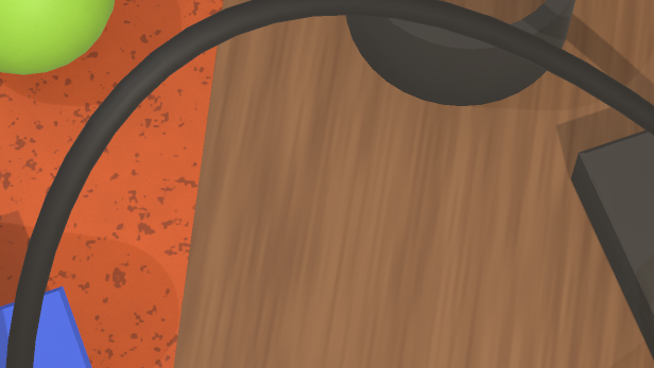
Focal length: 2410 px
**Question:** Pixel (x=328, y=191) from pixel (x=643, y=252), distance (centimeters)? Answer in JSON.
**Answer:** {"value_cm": 12.6}

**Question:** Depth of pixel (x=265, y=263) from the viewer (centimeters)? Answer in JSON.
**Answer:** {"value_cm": 92}

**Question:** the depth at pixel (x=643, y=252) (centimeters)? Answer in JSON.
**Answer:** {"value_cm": 89.6}

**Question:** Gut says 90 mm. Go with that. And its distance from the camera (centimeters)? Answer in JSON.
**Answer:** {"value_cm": 89.6}

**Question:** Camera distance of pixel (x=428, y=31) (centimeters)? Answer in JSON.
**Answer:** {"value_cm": 91}

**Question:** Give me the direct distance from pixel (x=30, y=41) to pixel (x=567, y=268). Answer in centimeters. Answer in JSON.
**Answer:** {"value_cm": 22.1}

